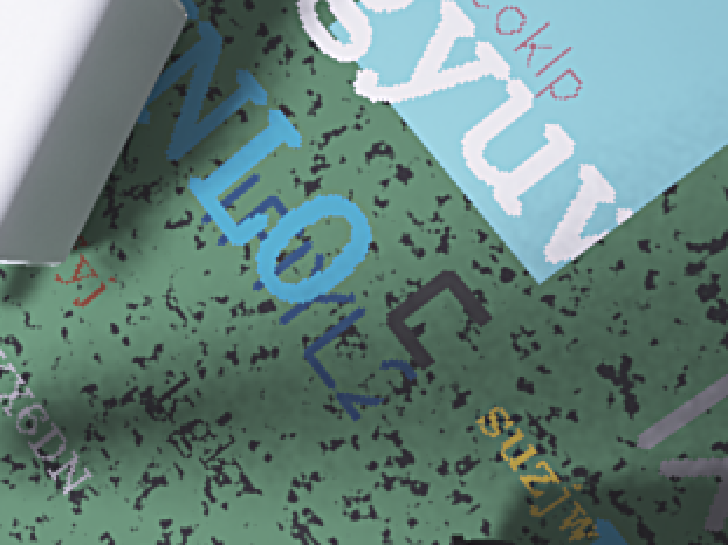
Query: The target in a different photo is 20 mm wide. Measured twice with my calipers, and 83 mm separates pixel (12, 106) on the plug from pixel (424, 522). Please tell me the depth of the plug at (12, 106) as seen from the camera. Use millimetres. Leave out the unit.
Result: 112
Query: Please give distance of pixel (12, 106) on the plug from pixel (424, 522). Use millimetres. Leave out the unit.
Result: 83
